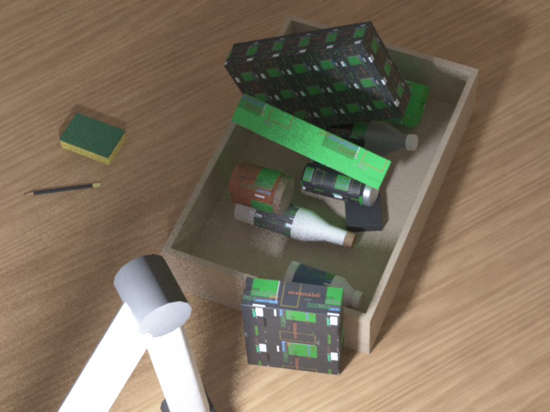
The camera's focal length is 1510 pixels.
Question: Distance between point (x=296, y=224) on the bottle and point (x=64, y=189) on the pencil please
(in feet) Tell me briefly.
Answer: About 1.5 feet, straight-line.

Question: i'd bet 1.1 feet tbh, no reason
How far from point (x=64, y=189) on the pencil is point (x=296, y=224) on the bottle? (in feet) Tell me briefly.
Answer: Close to 1.5 feet.

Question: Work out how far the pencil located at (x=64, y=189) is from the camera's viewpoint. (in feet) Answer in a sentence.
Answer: It's roughly 9.6 feet from the lens.

